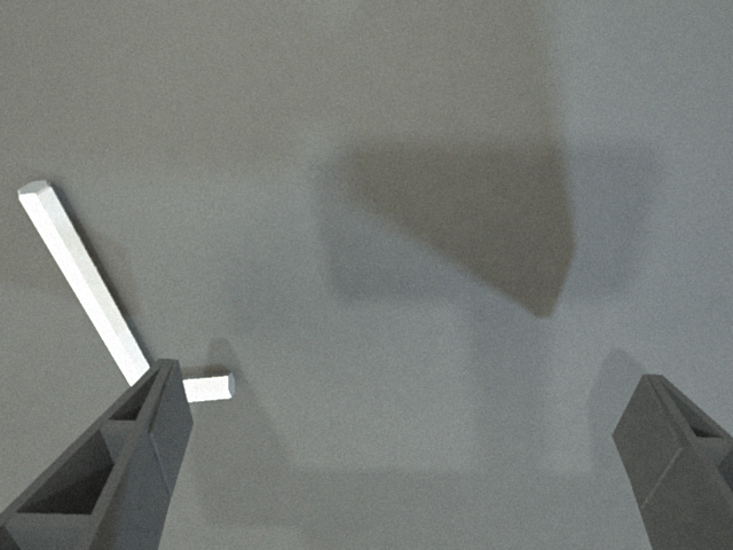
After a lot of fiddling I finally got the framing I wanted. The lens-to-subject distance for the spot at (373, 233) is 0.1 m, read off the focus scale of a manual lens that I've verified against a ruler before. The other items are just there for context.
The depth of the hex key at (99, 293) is 0.1 m.
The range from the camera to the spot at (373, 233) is 0.1 m.
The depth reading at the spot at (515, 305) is 0.11 m.
